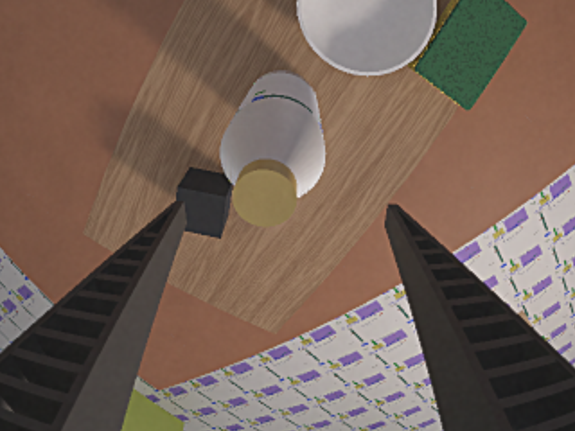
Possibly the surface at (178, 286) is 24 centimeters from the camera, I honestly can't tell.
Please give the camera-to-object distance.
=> About 44.5 centimeters
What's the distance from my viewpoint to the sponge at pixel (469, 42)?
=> About 27.3 centimeters
